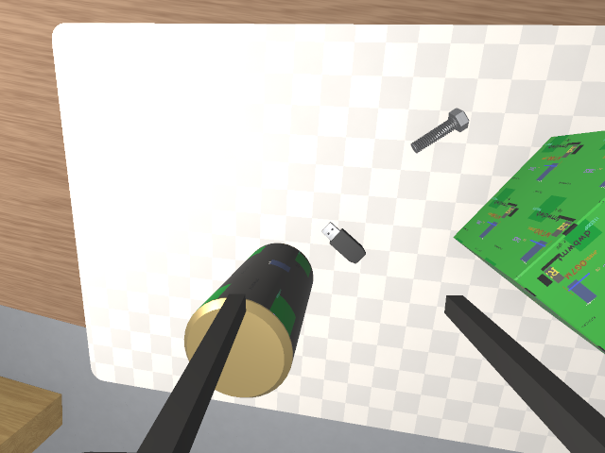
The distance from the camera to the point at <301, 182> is 262 millimetres.
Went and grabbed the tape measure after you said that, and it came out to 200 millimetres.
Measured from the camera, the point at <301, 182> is 200 millimetres away.
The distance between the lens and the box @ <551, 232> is 123 millimetres.
